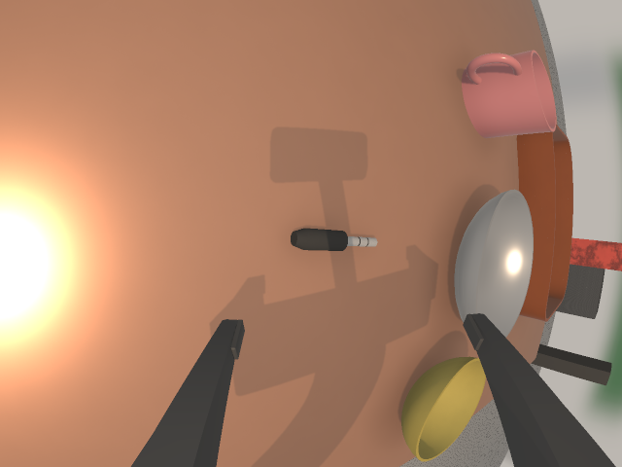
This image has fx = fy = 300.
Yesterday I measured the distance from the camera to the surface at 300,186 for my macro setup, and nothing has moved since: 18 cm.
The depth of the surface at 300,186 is 18 cm.
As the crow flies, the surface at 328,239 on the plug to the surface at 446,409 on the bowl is 27 cm.
